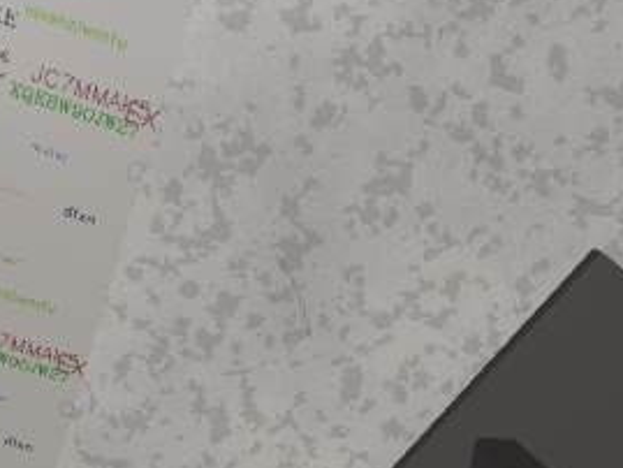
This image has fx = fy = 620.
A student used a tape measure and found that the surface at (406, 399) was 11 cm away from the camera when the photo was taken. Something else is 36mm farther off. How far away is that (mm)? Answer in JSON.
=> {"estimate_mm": 146}
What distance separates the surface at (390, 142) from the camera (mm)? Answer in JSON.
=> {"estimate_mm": 101}
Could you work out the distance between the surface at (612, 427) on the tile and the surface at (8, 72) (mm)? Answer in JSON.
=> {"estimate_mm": 116}
